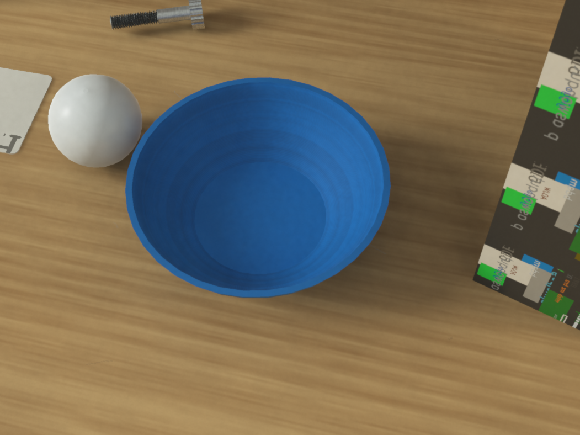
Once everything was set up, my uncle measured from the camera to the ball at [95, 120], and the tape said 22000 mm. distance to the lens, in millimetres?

22000 mm can't be right. It looks like about 411 mm.

